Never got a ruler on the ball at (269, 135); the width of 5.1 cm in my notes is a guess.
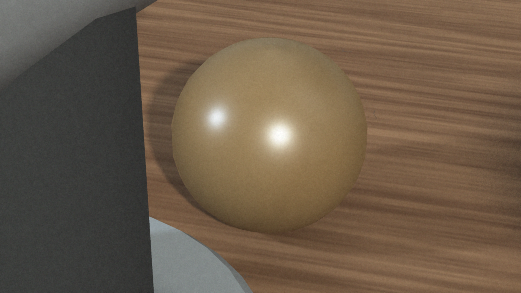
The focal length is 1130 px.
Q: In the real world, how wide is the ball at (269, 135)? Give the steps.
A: Distance ≈ 37.3 cm
Endpoints: (172, 139), (367, 130)
Size in the image = √((367 - 172)² + (139 - 130)²) = 195 px
Actual size = distance × size in the image / focal length = 37.3 × 195 / 1130 = 6.4 cm
